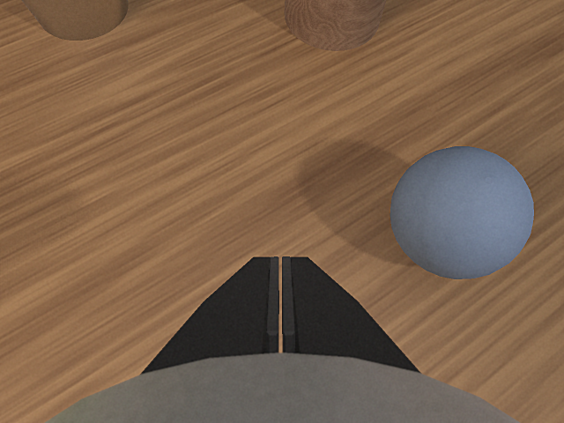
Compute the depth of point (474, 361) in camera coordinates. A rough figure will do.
Approx. 19 centimeters.
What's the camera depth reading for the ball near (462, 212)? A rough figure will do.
Approx. 16 centimeters.
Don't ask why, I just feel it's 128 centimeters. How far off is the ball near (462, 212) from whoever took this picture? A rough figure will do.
Approx. 16 centimeters.
